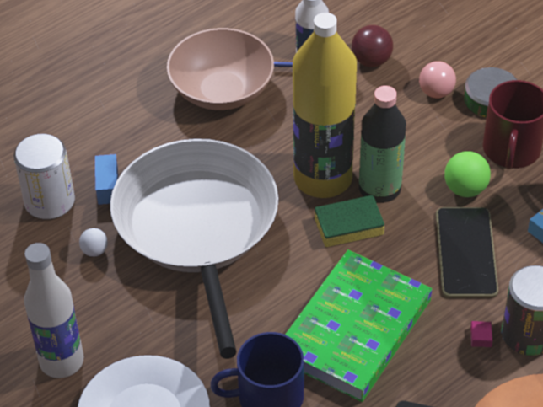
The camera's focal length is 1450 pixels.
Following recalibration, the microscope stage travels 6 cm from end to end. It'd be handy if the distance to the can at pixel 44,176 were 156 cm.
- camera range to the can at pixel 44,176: 204 cm.
